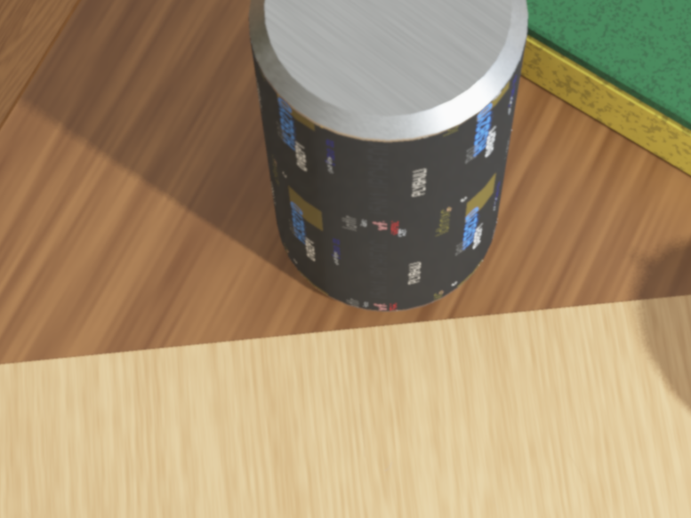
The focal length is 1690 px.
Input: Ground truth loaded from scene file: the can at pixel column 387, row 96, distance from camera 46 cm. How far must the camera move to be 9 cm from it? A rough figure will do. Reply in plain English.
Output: It works out to 37 cm.
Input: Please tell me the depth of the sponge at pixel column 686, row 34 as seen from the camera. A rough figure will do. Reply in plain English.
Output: The camera sees the sponge at pixel column 686, row 34 at a depth of 59 cm.
